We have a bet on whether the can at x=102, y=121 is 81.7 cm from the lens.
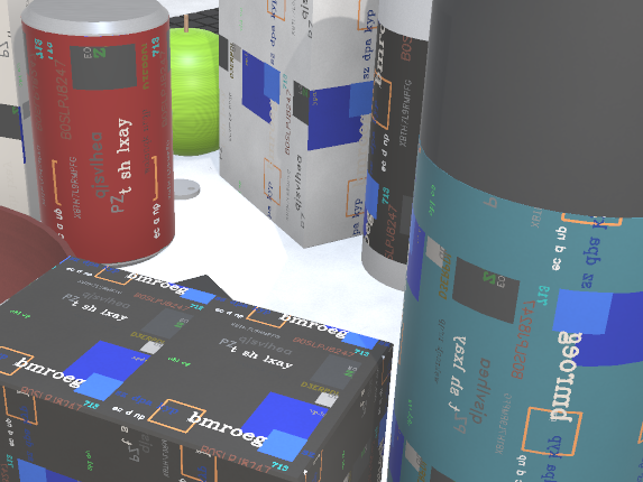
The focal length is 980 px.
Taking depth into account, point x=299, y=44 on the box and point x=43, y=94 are 12 cm apart.
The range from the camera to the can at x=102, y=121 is 44.1 cm.
